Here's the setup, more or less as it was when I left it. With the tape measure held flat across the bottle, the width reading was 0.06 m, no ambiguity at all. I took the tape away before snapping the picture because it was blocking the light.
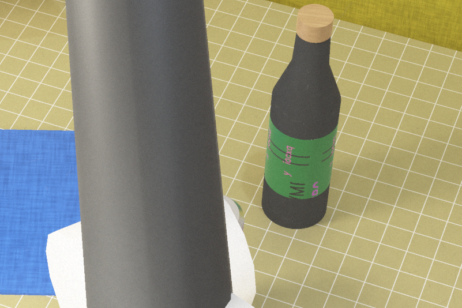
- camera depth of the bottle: 1.44 m
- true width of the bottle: 0.06 m
